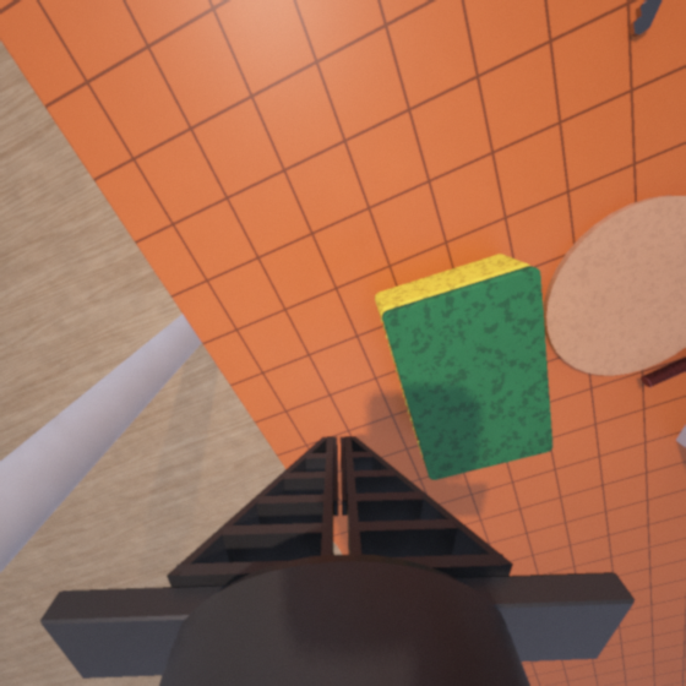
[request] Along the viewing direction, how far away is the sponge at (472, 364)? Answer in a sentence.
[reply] The depth is 16 centimeters.
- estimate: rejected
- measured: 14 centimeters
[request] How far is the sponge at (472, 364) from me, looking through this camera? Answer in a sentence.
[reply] It's 14 centimeters, as stated.
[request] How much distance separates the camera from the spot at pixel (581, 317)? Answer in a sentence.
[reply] It's 16 centimeters away.
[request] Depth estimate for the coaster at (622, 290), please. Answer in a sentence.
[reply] The depth is 16 centimeters.
